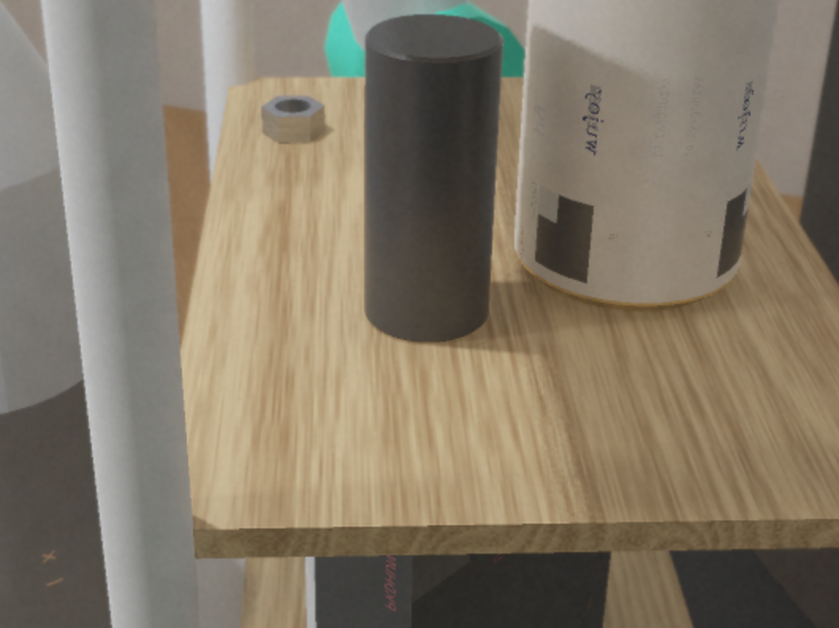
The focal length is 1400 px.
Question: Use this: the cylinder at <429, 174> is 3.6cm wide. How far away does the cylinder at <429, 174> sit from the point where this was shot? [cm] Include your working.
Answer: Real size = 3.6 cm (as stated)
Opposite edges: (364, 178), (494, 178)
Size in the image = 494 - 364 = 130 px
Depth = focal length * real size / size in the image = 1400 * 3.6 / 130 = 38.8 cm
